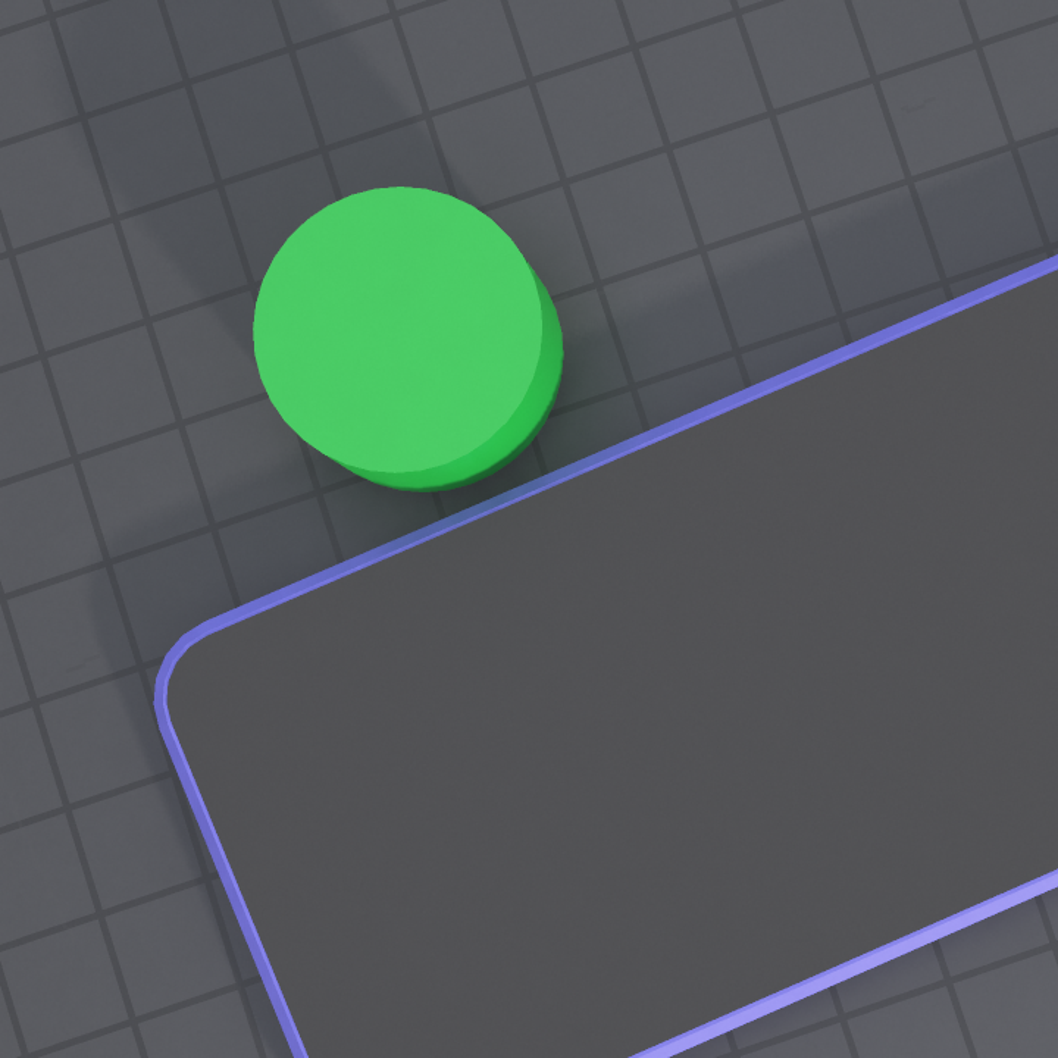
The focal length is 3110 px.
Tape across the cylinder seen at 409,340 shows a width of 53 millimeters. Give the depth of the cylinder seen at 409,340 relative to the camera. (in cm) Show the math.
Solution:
True size ≈ 5.3 cm (given)
Opposite edges: (297, 229), (520, 451)
Size in pixels = sqrt((520 - 297)^2 + (451 - 229)^2) = 315 px
Distance = focal length * true size / size in pixels = 3110 * 5.3 / 315 = 52.3 cm
